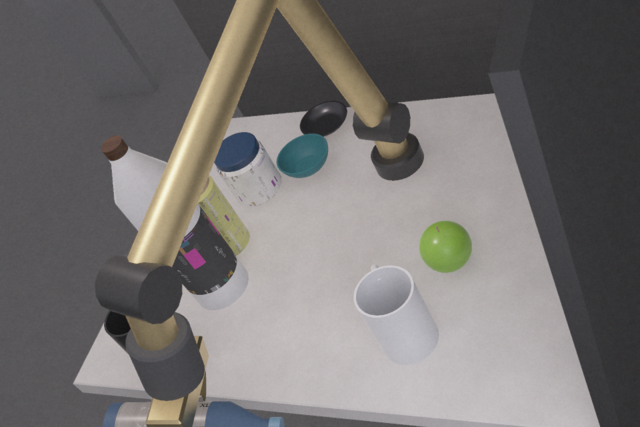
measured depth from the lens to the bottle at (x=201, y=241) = 1.15 m
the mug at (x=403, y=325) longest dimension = 0.128 m
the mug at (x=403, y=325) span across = 0.074 m
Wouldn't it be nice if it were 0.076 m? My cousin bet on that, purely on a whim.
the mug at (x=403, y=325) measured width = 0.074 m
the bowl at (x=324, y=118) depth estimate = 1.431 m
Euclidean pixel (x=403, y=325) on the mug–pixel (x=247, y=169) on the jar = 0.424 m
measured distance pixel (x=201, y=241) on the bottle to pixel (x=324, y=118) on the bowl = 0.386 m
